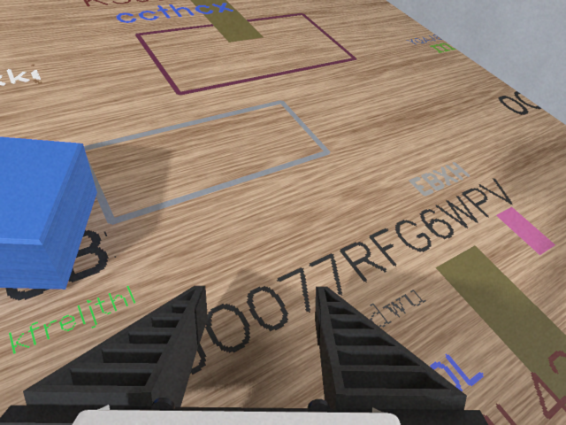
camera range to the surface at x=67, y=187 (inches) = 6.1
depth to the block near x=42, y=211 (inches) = 5.7
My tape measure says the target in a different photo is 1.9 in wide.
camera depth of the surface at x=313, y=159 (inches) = 9.2
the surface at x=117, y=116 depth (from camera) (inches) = 9.1
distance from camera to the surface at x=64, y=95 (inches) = 9.3
